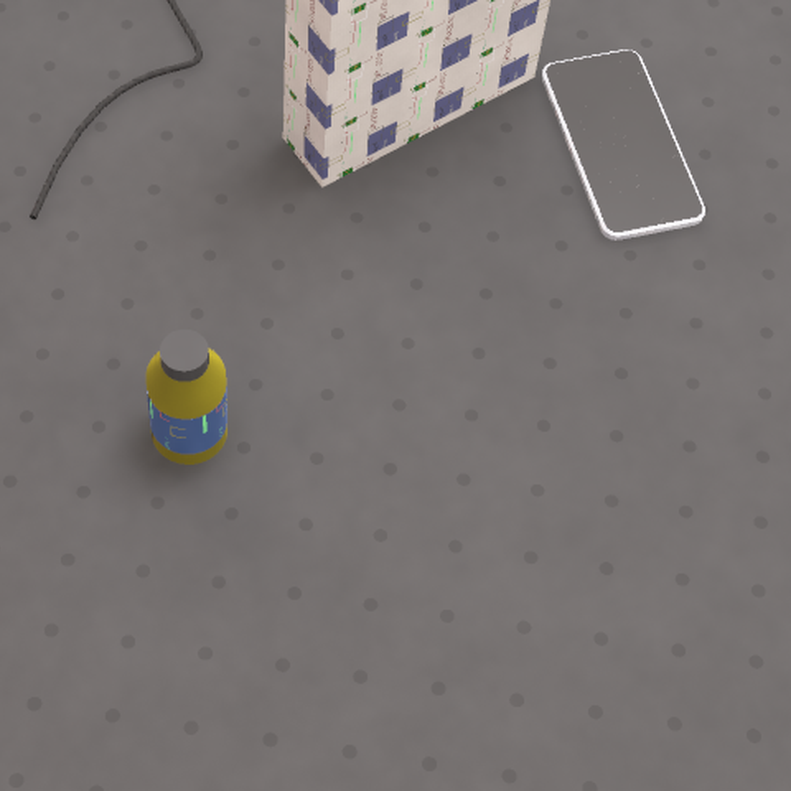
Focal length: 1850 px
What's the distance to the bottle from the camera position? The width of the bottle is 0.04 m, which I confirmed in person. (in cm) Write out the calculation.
Actual size = 4.0 cm (given)
Opposite edges: (149, 400), (226, 393)
Apparent size = sqrt((226 - 149)**2 + (400 - 393)**2) = 77 px
Distance from the camera = focal length * actual size / apparent size = 1850 * 4.0 / 77 = 96.1 cm
